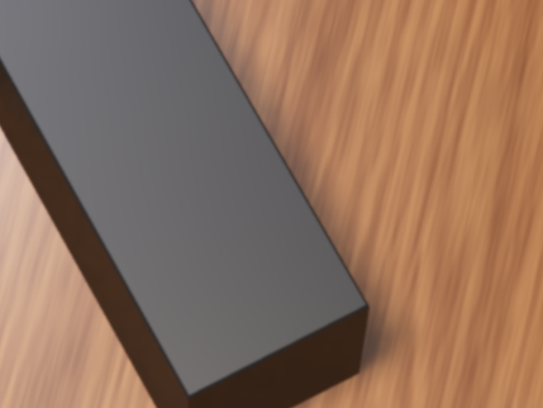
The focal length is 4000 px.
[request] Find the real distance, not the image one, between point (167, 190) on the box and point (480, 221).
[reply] Around 111 mm, point to point.
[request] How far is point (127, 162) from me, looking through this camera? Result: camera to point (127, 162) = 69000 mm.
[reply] About 1101 mm, going by the photo. Is 69000 mm a typo?
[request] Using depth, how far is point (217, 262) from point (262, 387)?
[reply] About 39 mm, straight-line.
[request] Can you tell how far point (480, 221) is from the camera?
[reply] Close to 1163 mm.
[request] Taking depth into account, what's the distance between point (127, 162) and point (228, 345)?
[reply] I get 60 mm.
